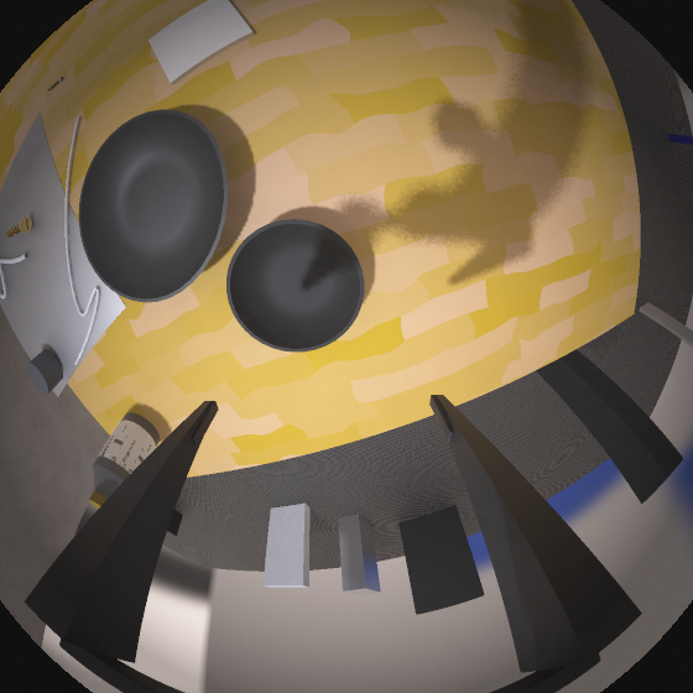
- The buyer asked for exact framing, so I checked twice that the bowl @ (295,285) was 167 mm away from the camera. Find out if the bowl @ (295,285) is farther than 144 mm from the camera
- Yes.
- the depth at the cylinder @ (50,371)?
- 166 mm.
